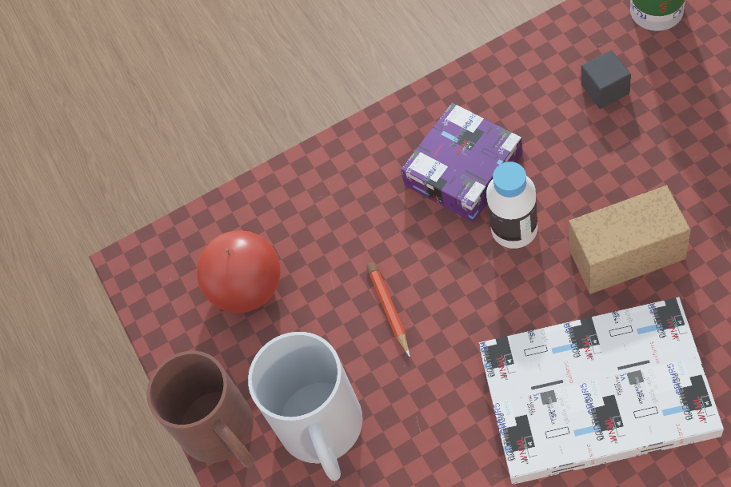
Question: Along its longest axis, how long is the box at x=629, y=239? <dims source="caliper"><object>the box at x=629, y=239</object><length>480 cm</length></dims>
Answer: Roughly 10.7 cm. The 480 cm figure must have the wrong number or unit.

